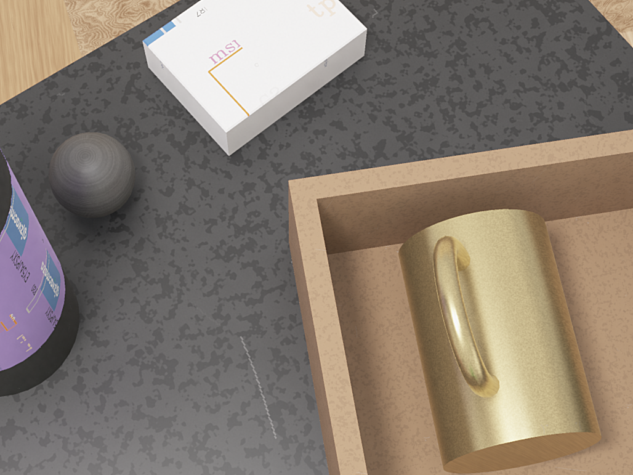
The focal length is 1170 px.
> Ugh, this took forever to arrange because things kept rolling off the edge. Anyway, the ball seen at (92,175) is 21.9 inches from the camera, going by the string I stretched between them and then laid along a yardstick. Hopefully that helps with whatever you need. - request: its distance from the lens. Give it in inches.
21.9 inches
